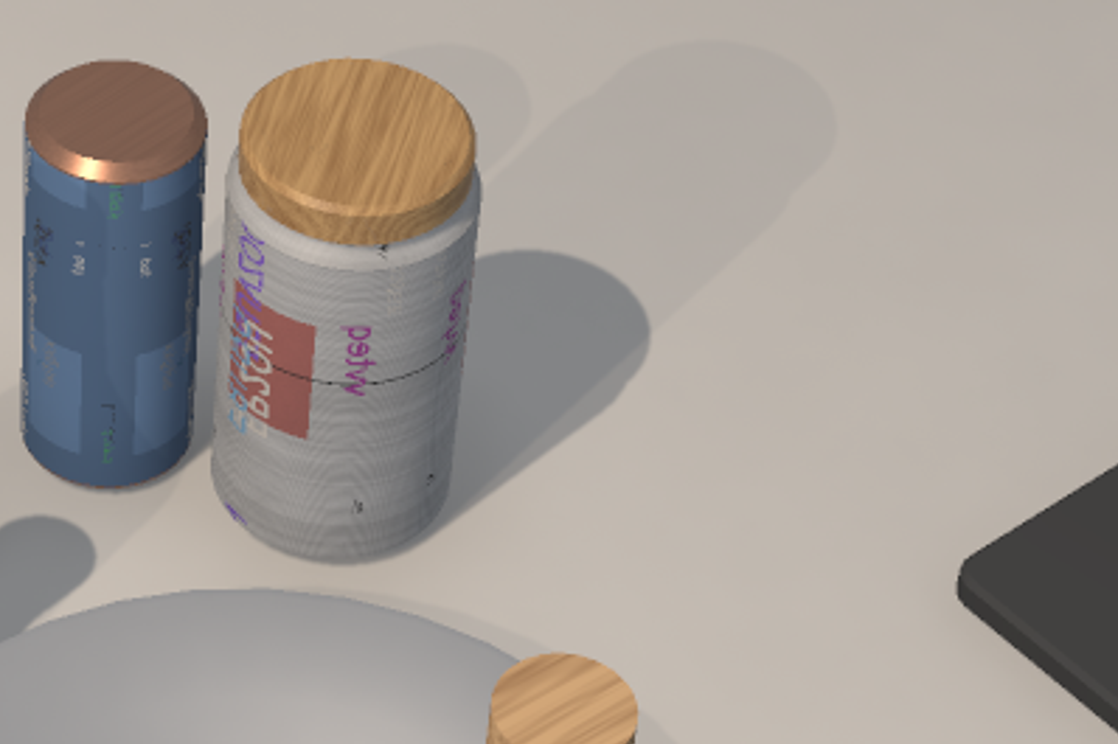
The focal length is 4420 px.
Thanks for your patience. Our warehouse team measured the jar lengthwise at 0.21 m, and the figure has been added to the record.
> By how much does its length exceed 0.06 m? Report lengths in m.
It works out to 0.15 m.
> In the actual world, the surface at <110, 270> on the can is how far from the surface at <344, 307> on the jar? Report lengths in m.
It comes to 0.1 m.
